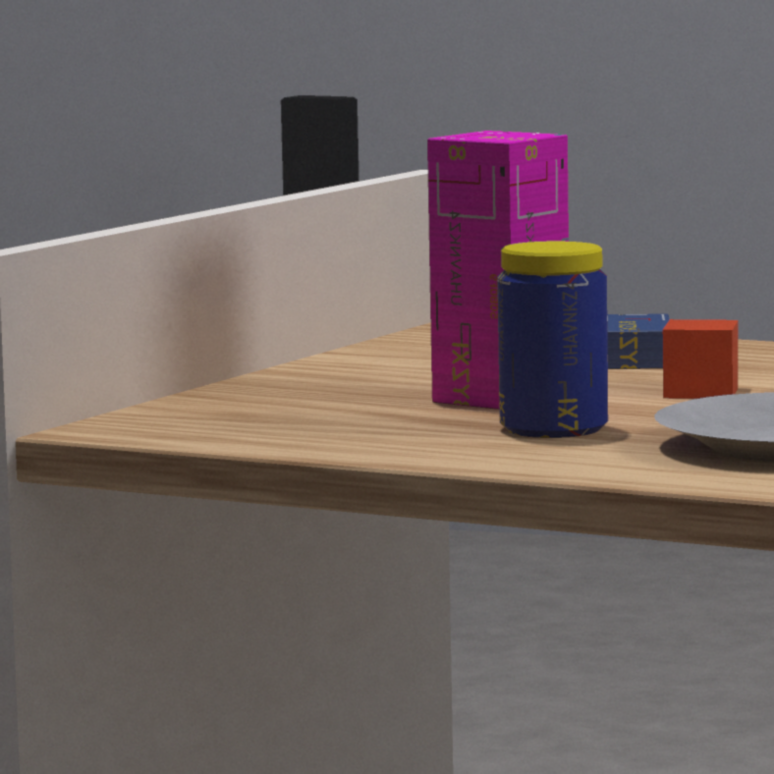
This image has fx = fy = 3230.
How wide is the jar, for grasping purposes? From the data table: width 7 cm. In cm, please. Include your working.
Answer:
True size = 7.0 cm (given)
Answer: 7.0 cm
